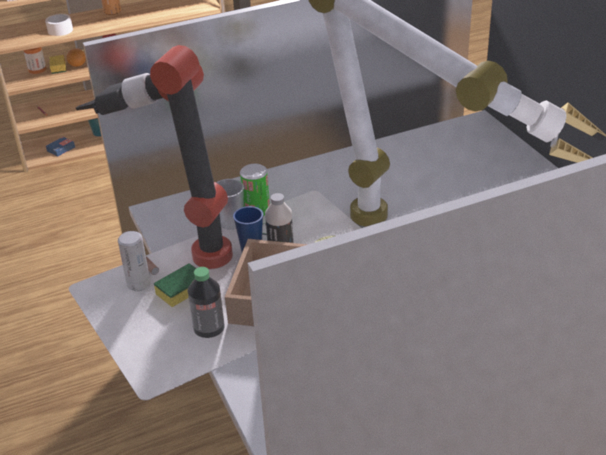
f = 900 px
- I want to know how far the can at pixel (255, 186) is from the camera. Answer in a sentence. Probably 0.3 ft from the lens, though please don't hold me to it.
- The depth is 7.1 ft.
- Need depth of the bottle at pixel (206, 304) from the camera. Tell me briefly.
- Roughly 6 ft from the viewpoint.
